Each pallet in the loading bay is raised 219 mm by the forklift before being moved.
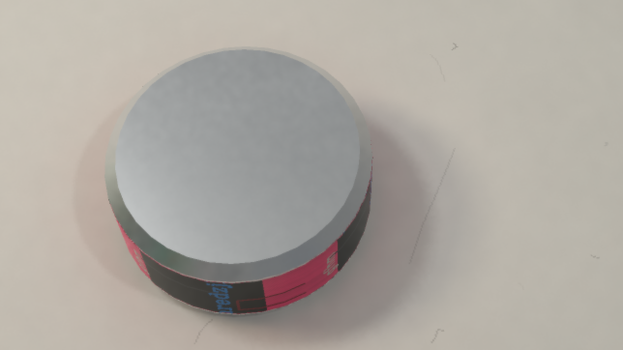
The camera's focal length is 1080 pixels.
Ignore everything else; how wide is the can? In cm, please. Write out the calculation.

Depth ≈ 33.6 cm
Edges: (105, 180), (370, 180)
Apparent span = 370 − 105 = 265 px
Physical span = depth × apparent span / focal length = 33.6 × 265 / 1080 = 8.2 cm
